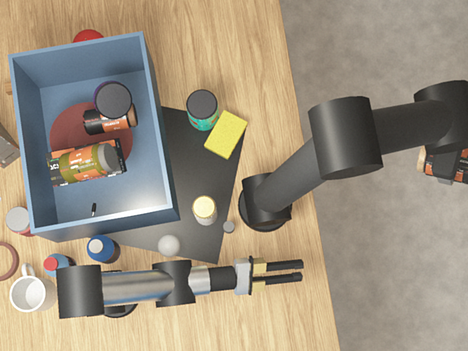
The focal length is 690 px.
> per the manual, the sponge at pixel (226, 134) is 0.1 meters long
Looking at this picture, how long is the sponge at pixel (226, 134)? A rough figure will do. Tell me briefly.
0.1 meters end to end.
